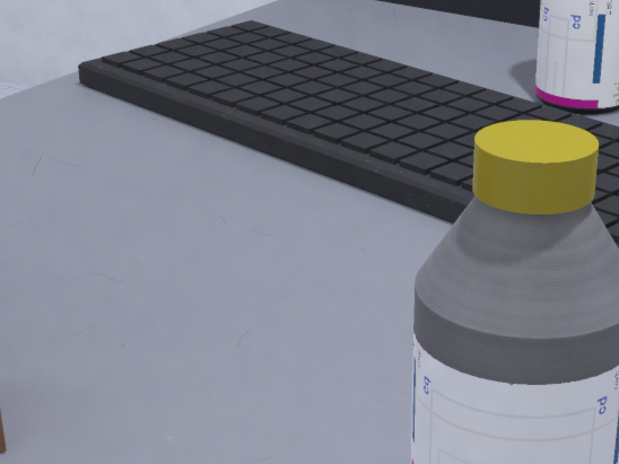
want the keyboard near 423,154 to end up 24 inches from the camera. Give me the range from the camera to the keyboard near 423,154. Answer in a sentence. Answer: The camera sees the keyboard near 423,154 at a depth of 24.9 inches.
